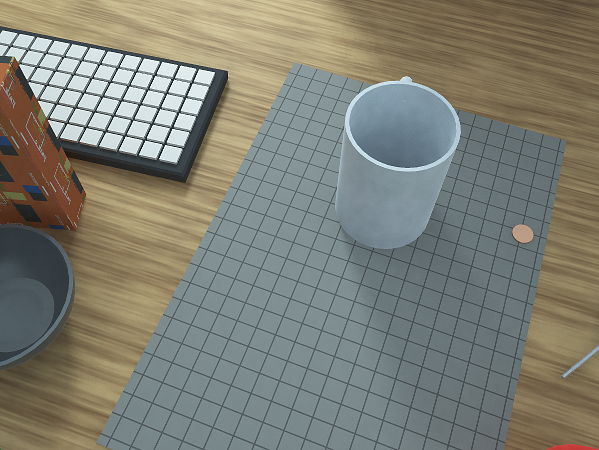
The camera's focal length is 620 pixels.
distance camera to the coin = 0.535 m
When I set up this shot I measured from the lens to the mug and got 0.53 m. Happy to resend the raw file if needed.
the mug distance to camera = 0.53 m
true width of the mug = 0.08 m
